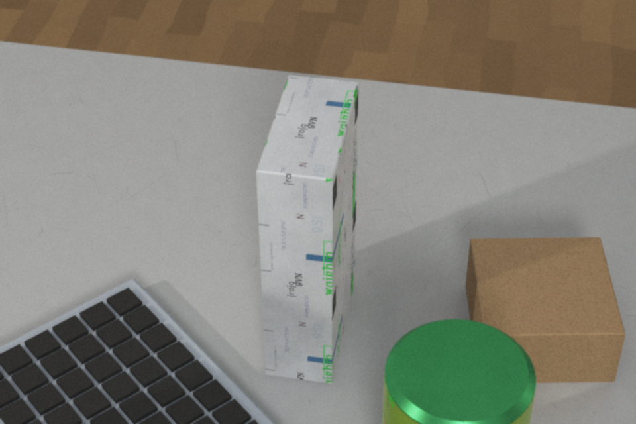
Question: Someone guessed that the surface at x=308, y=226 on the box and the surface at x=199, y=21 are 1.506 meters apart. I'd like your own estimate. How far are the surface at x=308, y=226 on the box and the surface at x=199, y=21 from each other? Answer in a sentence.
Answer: Measured point to point, the surface at x=308, y=226 on the box and the surface at x=199, y=21 are 1.646 meters apart.

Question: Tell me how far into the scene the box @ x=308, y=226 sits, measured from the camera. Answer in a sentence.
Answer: The camera sees the box @ x=308, y=226 at a depth of 0.684 meters.

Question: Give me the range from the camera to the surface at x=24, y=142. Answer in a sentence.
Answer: The distance from the camera to the surface at x=24, y=142 is 0.938 meters.

